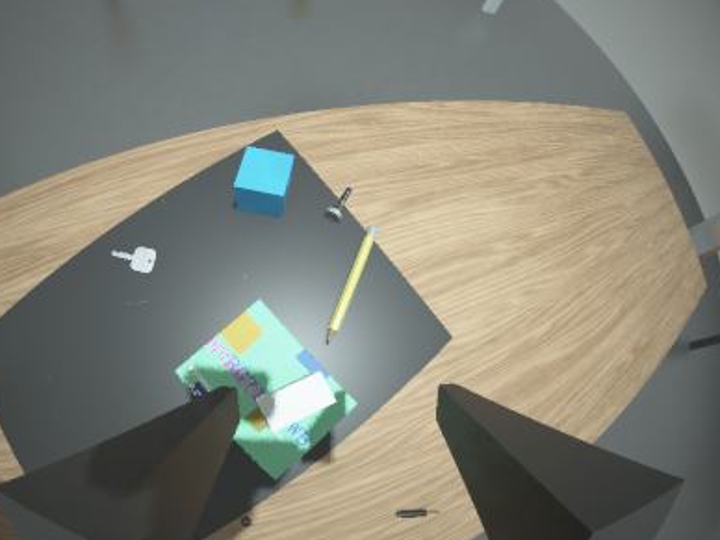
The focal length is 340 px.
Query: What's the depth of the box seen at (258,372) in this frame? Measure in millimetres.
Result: approx. 270 millimetres
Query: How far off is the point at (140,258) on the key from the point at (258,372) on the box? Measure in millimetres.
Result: approx. 188 millimetres
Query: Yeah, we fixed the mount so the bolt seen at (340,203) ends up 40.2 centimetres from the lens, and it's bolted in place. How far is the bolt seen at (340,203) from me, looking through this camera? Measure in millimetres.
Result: 402 millimetres
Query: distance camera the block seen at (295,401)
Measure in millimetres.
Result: approx. 247 millimetres
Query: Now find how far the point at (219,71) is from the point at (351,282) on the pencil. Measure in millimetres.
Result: approx. 1468 millimetres
